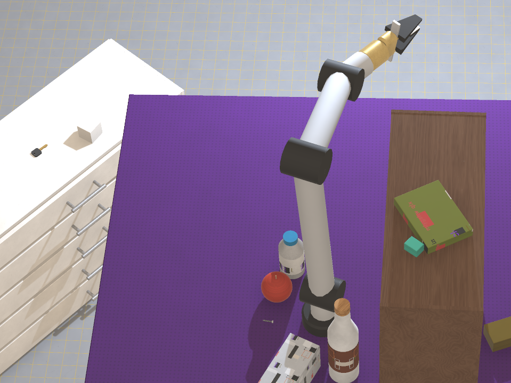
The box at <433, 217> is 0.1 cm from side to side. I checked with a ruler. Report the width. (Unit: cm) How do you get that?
0.1 cm can't be right, so I'll go by the picture.
Distance from the camera ~ 303.3 cm
Edges: (411, 231), (454, 202)
Size in pixels = sqrt((454 - 411)**2 + (231 - 202)**2) = 52 px
Focal length ~ 1720 px
Actual size = distance from the camera * size in pixels / focal length = 303.3 * 52 / 1720 = 9.2 cm
